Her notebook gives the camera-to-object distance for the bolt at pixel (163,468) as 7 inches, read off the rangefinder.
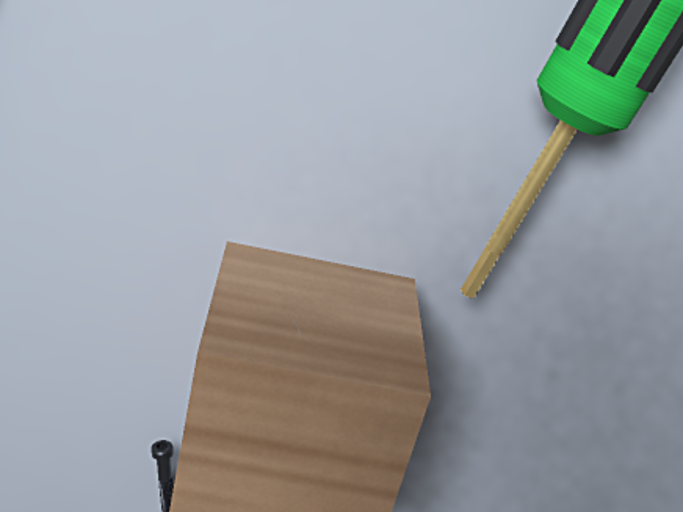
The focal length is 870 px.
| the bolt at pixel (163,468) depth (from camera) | 7 inches |
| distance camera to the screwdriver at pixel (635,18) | 5 inches |
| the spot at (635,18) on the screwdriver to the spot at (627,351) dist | 3 inches |
